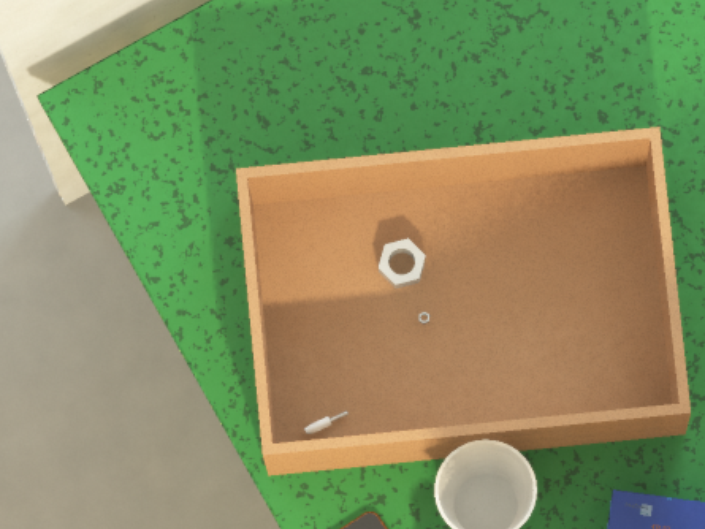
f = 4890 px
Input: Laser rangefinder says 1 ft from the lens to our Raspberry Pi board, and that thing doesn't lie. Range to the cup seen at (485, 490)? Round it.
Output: 15 ft.
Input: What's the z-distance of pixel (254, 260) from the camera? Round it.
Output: 14 ft.
